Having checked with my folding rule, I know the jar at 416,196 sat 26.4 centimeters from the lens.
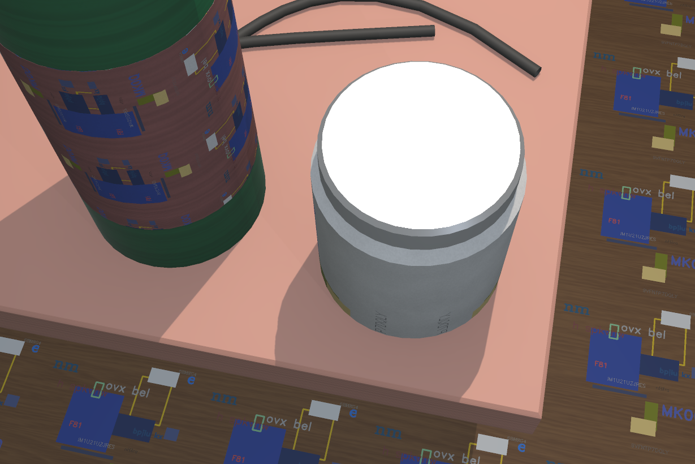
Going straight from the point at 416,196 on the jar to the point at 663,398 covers 67.1 centimeters.
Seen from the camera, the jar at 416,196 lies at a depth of 26.4 centimeters.
